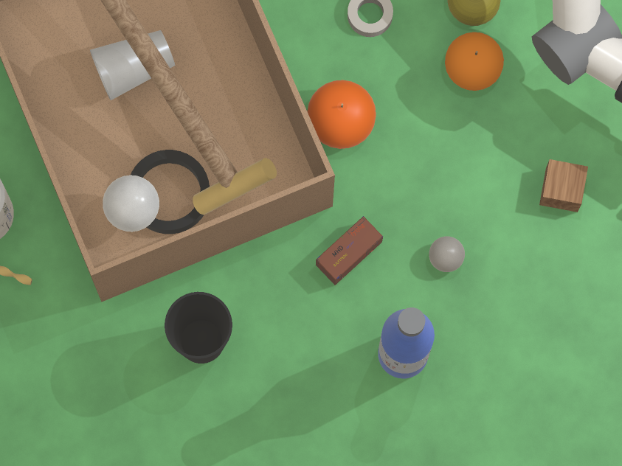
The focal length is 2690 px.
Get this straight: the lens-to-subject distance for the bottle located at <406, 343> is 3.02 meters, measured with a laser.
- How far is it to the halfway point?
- 1.51 meters
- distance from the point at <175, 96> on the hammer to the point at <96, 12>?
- 0.21 meters
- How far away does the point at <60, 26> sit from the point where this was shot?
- 3.27 meters
